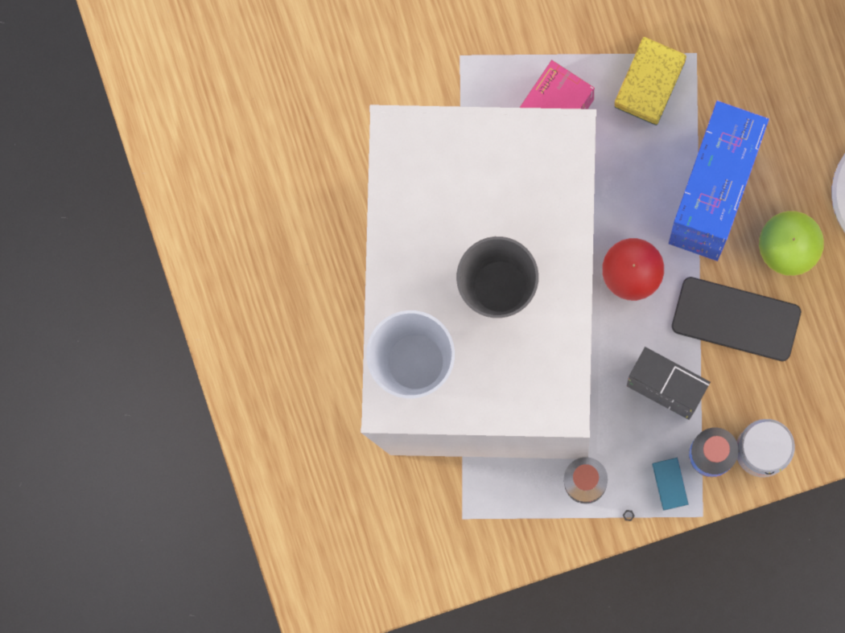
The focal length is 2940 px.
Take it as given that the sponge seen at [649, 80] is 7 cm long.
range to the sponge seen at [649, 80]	267 cm
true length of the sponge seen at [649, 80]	7 cm
